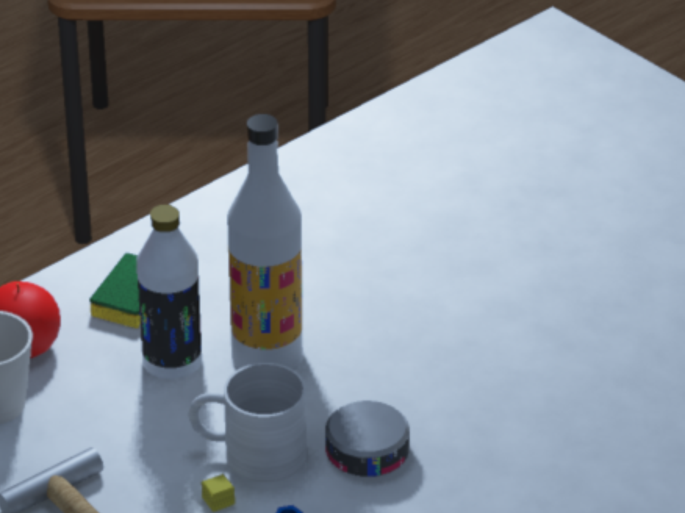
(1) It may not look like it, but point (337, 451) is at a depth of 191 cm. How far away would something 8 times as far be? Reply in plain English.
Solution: Going by the figure you gave, it's 1528 cm.
